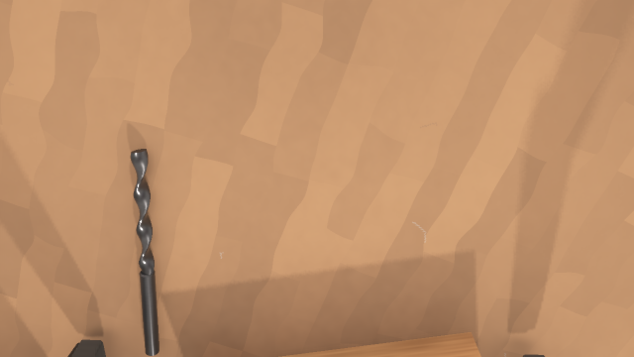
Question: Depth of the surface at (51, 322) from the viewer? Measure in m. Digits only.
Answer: 0.125

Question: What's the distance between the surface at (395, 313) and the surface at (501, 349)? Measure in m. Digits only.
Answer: 0.031

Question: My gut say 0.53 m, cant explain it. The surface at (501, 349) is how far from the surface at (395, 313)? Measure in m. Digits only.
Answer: 0.031

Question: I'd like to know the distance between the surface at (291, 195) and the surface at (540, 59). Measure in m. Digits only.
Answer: 0.058

